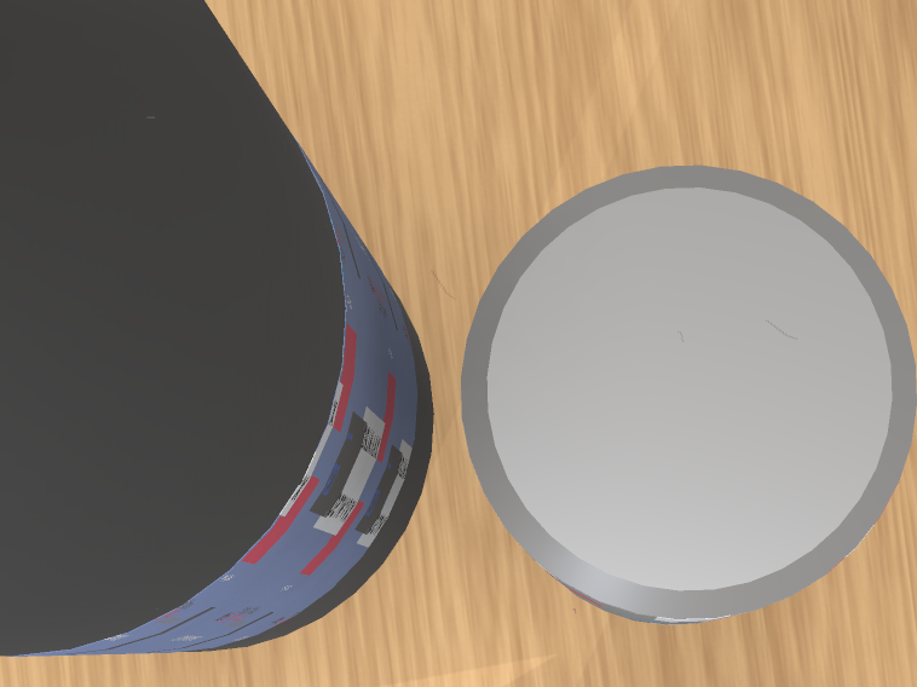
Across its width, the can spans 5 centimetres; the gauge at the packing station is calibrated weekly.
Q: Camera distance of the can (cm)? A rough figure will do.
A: ~28 centimetres
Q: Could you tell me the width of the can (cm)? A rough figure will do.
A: 5 centimetres
